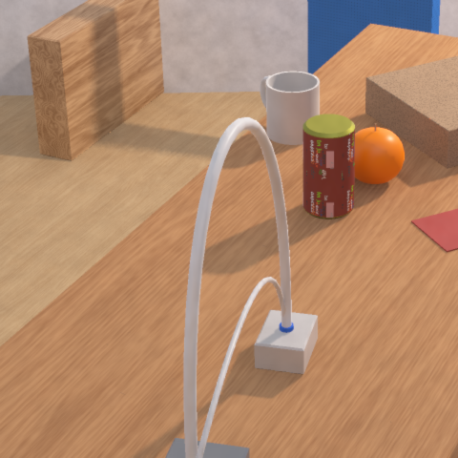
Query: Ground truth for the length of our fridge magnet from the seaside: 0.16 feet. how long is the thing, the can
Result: about 0.4 feet
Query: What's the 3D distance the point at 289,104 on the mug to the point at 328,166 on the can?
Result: about 0.7 feet
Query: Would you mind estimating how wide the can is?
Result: about 0.2 feet
